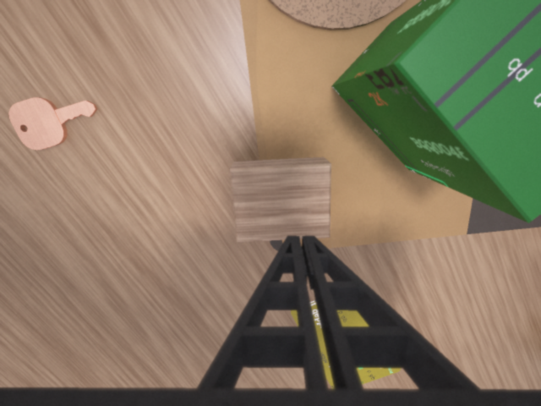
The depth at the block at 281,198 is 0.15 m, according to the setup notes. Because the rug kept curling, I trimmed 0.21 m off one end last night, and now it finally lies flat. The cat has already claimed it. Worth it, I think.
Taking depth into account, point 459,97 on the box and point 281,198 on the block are 0.09 m apart.
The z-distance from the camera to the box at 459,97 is 0.08 m.
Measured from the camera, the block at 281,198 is 0.15 m away.
